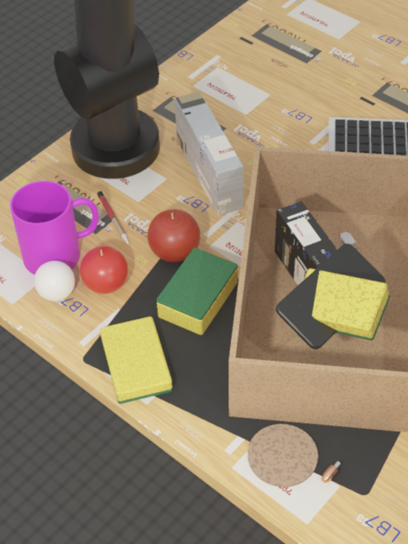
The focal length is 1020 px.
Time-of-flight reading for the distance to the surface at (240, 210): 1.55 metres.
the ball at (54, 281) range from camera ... 1.4 metres.
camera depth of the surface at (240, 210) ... 1.55 metres.
